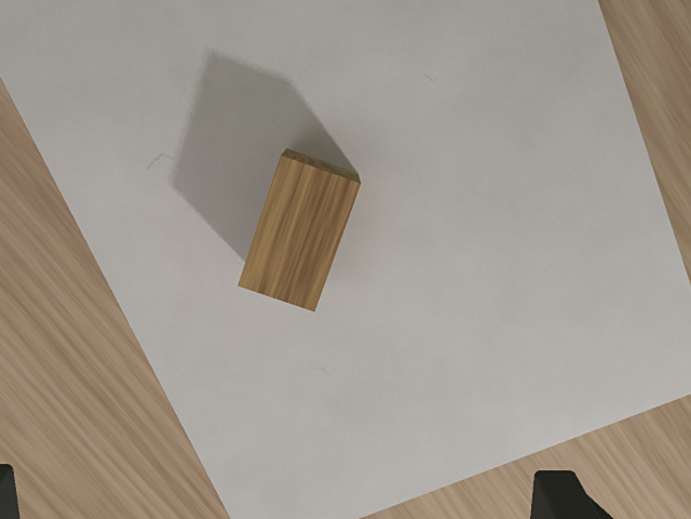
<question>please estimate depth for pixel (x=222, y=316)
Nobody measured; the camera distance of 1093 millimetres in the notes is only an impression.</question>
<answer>about 322 millimetres</answer>
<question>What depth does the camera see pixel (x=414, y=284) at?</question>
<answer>about 320 millimetres</answer>
